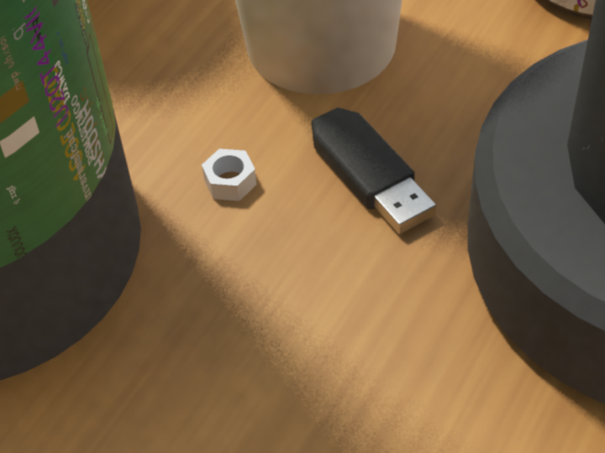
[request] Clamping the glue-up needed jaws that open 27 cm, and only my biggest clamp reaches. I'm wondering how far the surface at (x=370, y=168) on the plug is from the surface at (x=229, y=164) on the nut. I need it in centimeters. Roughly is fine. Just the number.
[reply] 4
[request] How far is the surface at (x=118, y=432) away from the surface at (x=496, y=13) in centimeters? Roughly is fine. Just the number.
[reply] 18
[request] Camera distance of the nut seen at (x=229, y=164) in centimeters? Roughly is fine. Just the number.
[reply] 32
